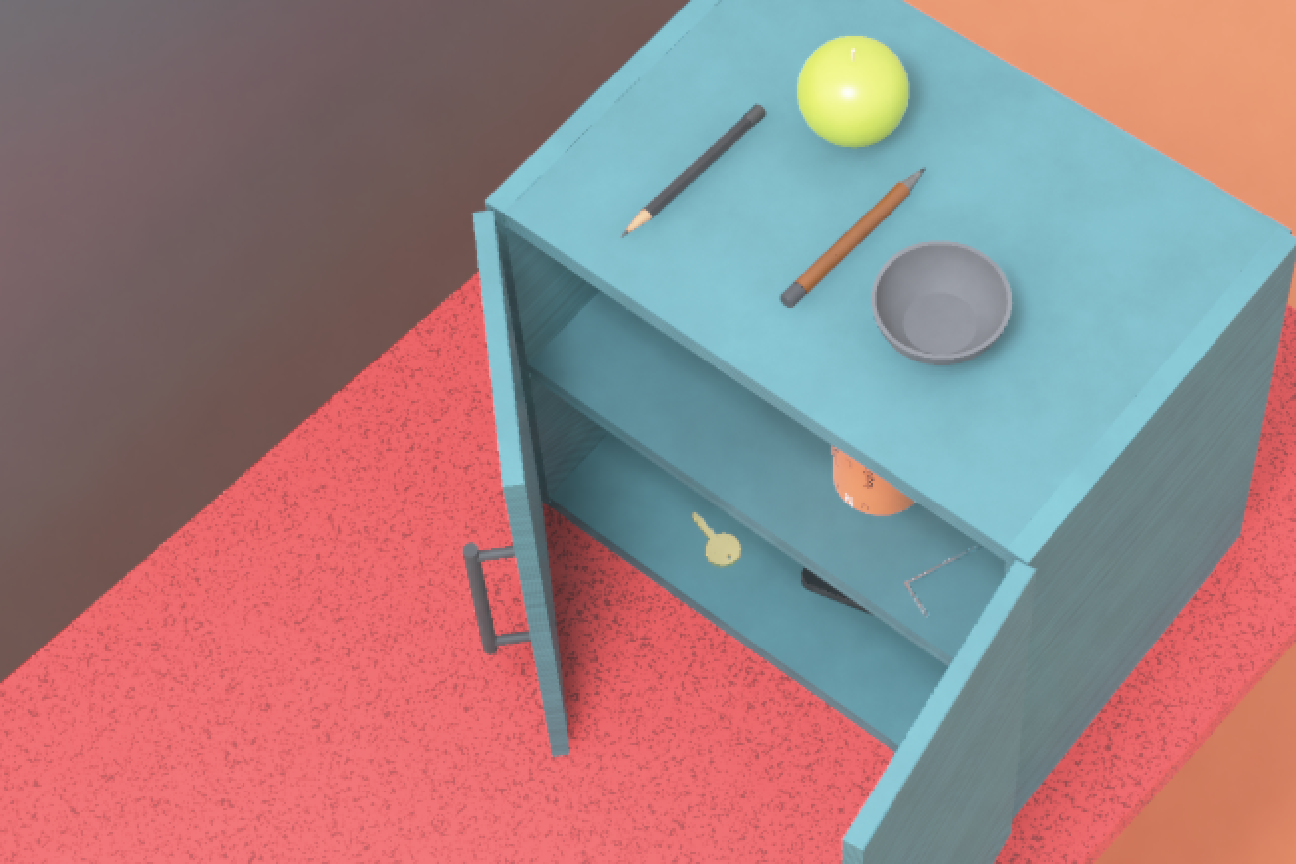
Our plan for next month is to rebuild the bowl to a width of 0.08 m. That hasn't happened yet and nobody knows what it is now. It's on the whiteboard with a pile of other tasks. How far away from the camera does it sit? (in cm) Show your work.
Physical span ≈ 8.8 cm
Edge pixels: (871, 302), (1010, 302)
Span in the image = 1010 − 871 = 139 px
Focal length ≈ 3130 px
Depth = focal length × physical span / span in the image = 3130 × 8.8 / 139 = 198.2 cm
